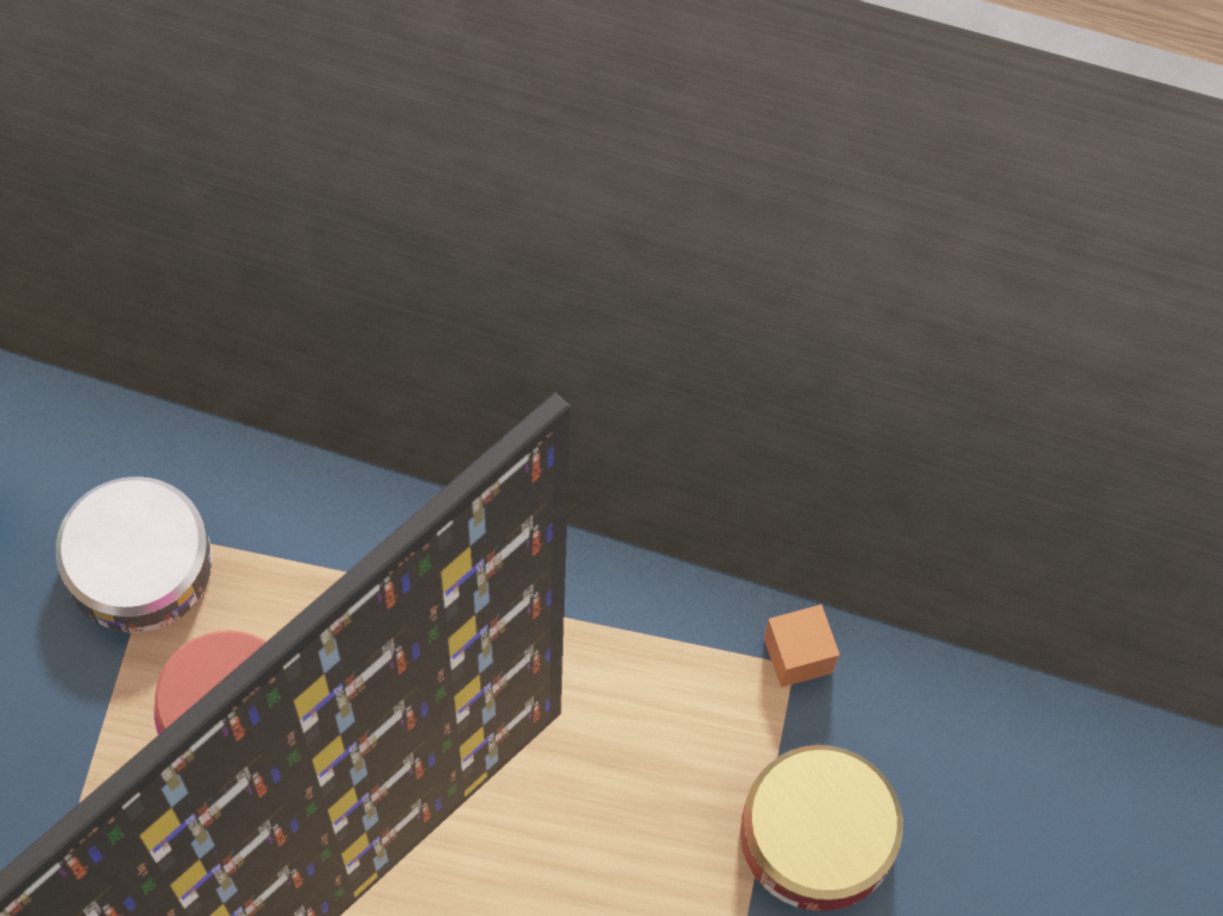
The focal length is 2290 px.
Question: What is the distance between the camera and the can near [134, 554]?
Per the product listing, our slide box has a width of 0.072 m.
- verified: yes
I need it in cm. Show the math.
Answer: True size ~ 8.4 cm
Opposite edges: (65, 584), (204, 524)
Size in pixels = sqrt((204 - 65)**2 + (584 - 524)**2) = 151 px
Distance from the camera = focal length * true size / size in pixels = 2290 * 8.4 / 151 = 127.4 cm
